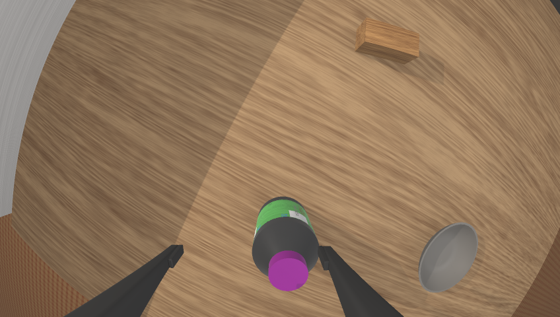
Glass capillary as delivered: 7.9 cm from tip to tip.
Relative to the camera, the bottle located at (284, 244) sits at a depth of 19.3 cm.
